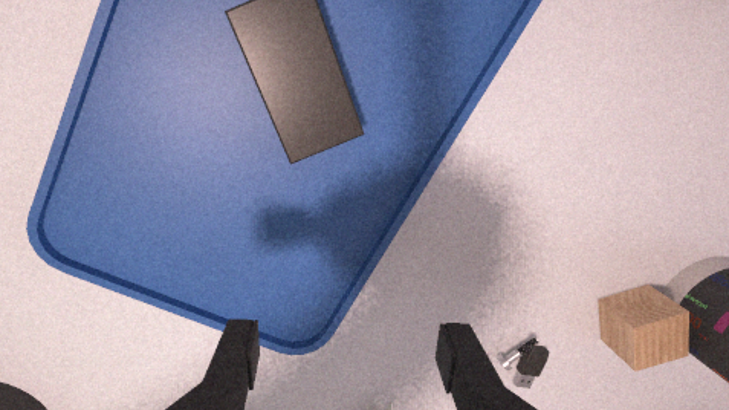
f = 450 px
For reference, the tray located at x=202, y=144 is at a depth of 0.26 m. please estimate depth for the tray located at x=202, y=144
0.26 m
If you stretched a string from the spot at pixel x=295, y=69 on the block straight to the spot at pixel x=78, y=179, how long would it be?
0.146 m
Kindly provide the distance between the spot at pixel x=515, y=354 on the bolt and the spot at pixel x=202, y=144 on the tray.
0.272 m
